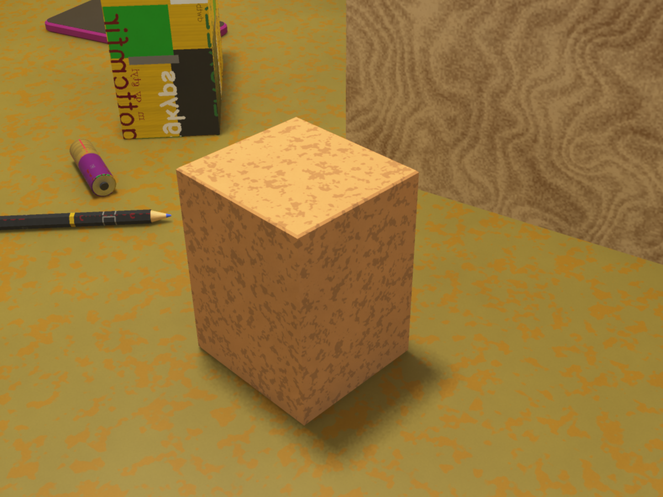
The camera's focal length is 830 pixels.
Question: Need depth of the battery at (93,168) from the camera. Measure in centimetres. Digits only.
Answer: 47.6

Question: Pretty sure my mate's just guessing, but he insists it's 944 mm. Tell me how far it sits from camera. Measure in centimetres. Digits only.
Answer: 47.6

